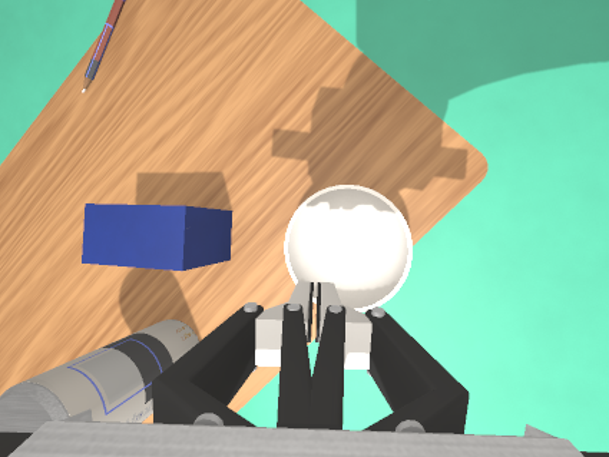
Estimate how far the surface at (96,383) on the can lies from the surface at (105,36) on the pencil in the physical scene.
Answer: 34 cm
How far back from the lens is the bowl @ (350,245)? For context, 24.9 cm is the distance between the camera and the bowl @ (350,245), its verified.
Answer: 24.9 cm
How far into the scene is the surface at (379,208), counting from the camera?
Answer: 22.6 cm
